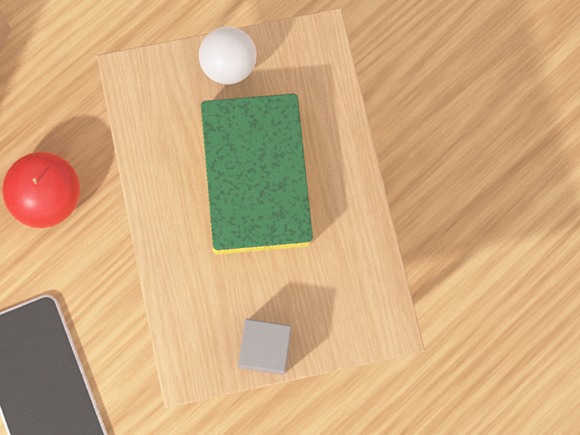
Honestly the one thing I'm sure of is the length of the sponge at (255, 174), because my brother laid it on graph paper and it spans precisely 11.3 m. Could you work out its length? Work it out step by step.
11.3 m can't be right, so I'll go by the picture.
Distance ≈ 87.3 cm
Endpoints: (250, 96), (263, 250)
Size in the image = √((263 − 250)² + (250 − 96)²) = 155 px
Focal length ≈ 1210 px
Actual size = distance × size in the image / focal length = 87.3 × 155 / 1210 = 11.2 cm
